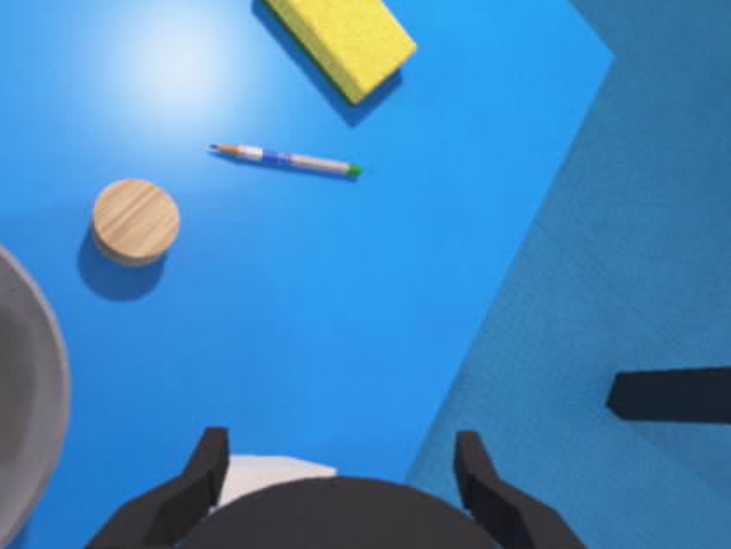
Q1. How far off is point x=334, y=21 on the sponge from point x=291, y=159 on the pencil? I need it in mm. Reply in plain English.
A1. Taking depth into account, point x=291, y=159 on the pencil and point x=334, y=21 on the sponge are 102 millimeters apart.

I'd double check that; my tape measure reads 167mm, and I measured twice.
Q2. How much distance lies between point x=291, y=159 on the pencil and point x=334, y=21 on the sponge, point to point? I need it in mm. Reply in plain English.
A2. The straight-line distance between point x=291, y=159 on the pencil and point x=334, y=21 on the sponge is 167 millimeters.

